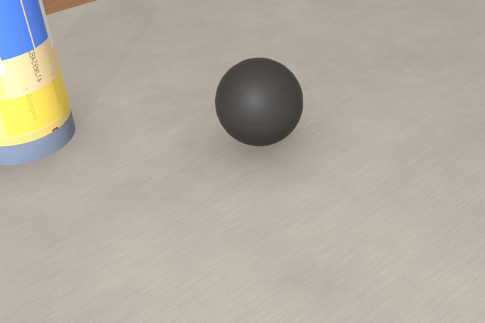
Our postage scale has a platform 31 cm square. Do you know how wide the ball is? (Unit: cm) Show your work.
Depth ≈ 38.3 cm
Edges: (215, 101), (302, 101)
Apparent size = 302 − 215 = 87 px
Focal length ≈ 620 px
True size = depth × apparent size / focal length = 38.3 × 87 / 620 = 5.4 cm
